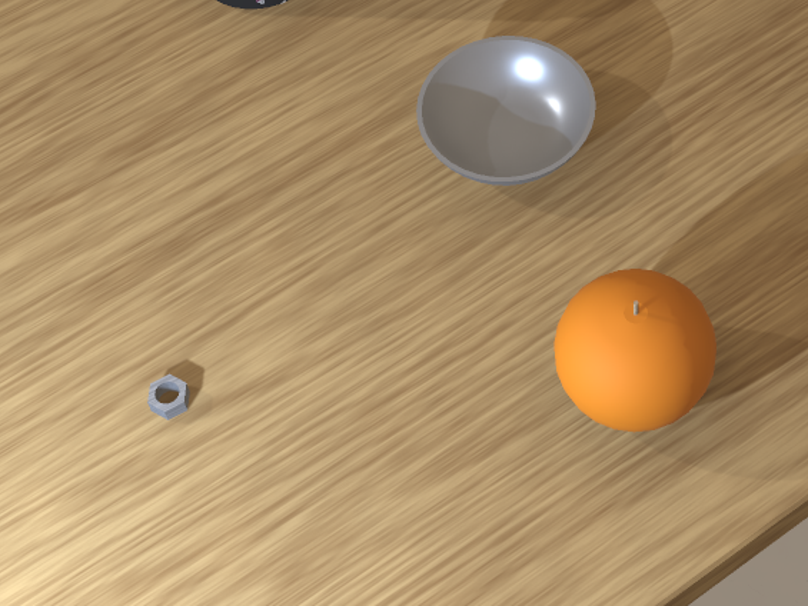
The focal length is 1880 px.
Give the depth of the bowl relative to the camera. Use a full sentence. The bowl is at a depth of 43.5 inches.
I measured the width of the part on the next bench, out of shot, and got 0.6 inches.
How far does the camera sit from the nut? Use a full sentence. The distance from the camera to the nut is 39.4 inches.
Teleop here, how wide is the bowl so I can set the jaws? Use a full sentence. The bowl measures 3.8 inches across.
